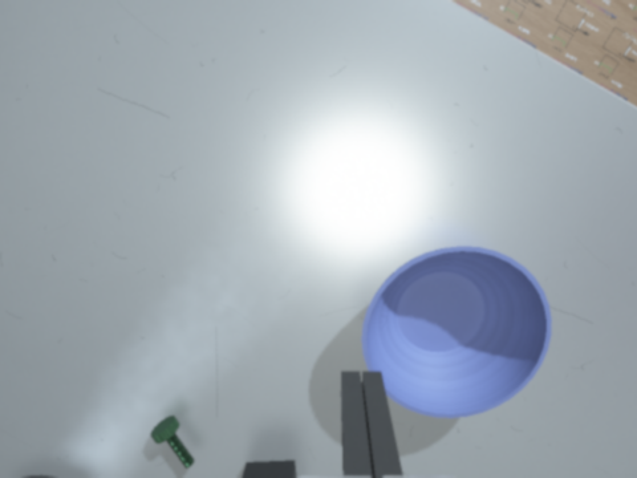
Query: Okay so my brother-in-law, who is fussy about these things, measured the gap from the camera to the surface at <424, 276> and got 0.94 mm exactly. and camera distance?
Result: About 239 mm, going by the photo. Is 0.94 mm a typo?
